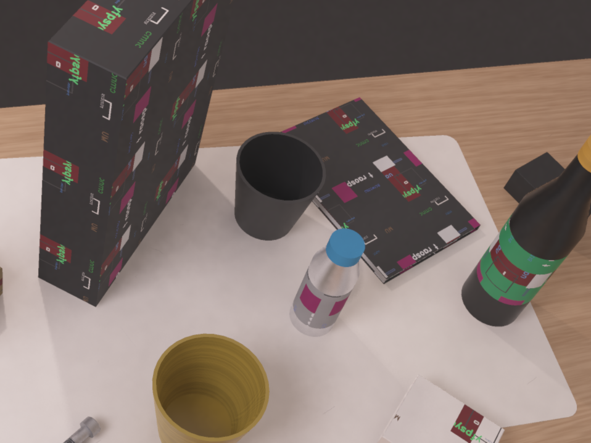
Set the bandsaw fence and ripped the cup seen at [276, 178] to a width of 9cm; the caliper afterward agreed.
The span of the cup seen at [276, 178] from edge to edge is 9cm.
